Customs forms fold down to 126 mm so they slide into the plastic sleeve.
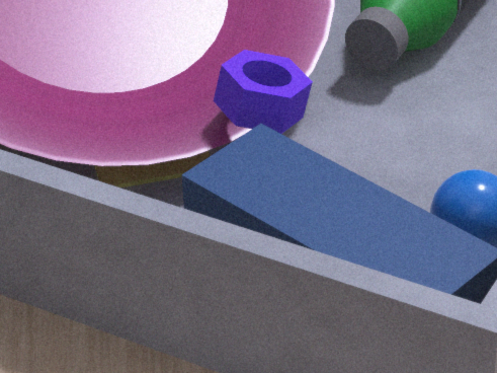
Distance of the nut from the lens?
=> Roughly 836 mm.
